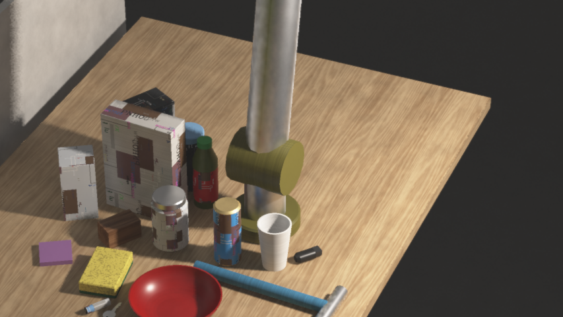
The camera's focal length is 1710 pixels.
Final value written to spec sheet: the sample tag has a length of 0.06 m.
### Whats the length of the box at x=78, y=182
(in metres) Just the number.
0.15

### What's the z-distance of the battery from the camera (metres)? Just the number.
3.21

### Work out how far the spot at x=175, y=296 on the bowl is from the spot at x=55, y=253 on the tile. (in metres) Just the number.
0.27

